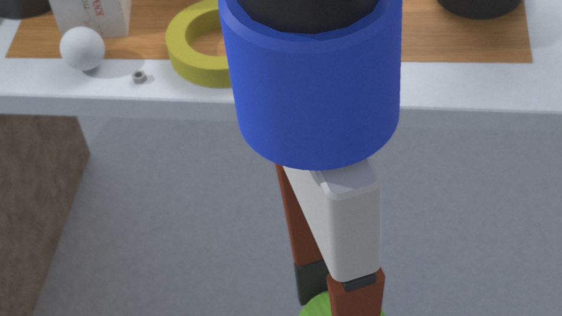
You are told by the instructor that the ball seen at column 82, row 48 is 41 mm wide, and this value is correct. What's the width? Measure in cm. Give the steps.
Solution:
True size = 4.1 cm, as given
There's nothing to calculate: the width is 4.1 cm.
